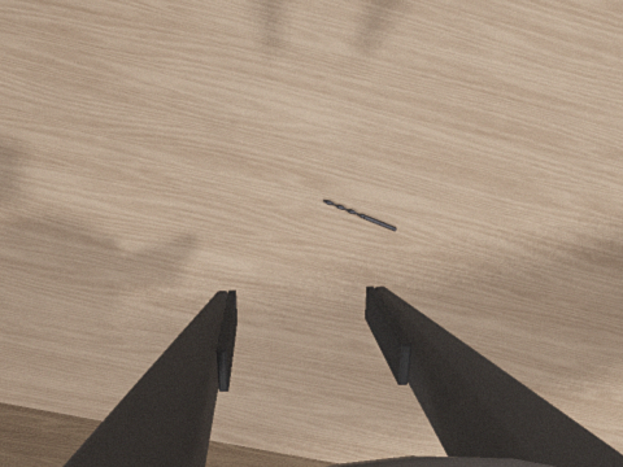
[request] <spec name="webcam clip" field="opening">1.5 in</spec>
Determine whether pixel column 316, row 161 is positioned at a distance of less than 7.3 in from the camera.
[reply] No
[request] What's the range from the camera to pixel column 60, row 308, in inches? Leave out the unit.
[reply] 10.8
